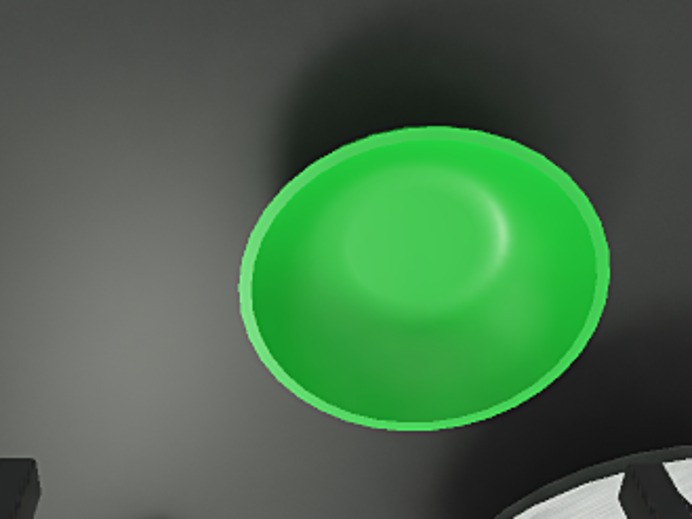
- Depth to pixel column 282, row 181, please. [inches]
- 8.7 inches.
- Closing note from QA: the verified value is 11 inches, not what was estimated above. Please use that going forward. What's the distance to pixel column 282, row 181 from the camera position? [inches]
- 11 inches.
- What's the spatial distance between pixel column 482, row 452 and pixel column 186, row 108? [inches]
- 7.3 inches.
